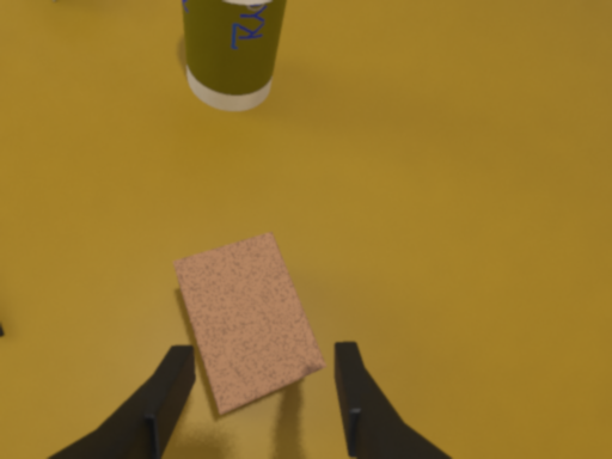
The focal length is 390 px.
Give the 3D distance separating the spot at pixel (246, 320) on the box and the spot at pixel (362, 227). 11.1 centimeters
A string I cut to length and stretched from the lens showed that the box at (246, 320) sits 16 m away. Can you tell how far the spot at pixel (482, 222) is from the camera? 26.7 centimeters
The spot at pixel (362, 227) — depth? 24.4 centimeters
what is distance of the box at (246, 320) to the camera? Roughly 16 centimeters. The 16 m figure must have the wrong number or unit.
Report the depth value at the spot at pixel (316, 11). 31.5 centimeters
